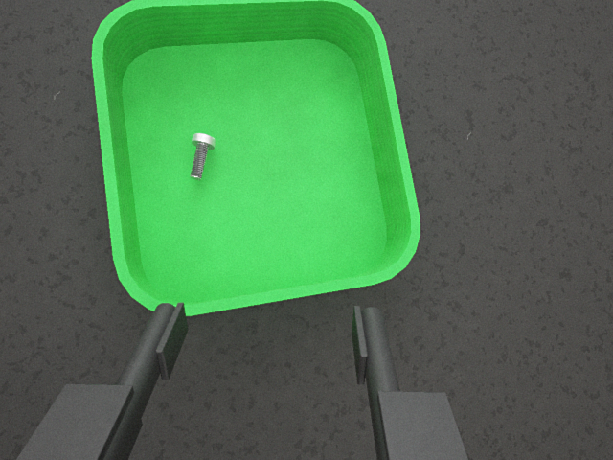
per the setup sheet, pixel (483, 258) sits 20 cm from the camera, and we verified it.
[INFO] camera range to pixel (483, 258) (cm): 20
